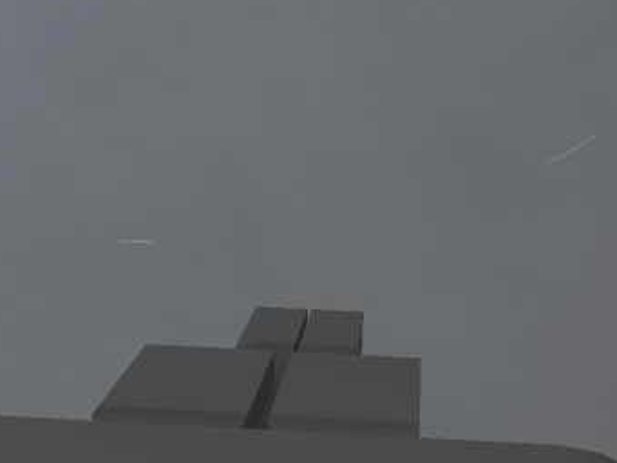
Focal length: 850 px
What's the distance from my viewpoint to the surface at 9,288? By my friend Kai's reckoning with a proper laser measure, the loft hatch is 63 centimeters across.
29.5 centimeters
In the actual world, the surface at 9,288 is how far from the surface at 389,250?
12.6 centimeters
